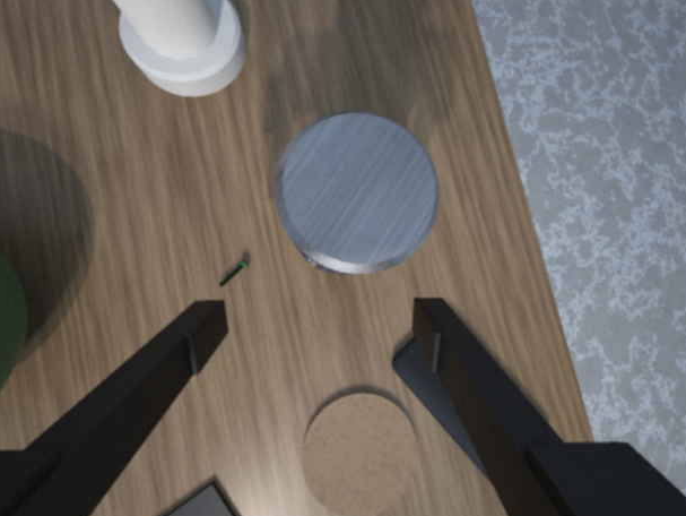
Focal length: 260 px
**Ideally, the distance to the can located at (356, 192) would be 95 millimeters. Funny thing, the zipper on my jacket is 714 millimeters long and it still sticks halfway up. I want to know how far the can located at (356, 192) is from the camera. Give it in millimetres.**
about 110 millimeters

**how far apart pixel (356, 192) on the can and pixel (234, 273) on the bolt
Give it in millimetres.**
about 136 millimeters

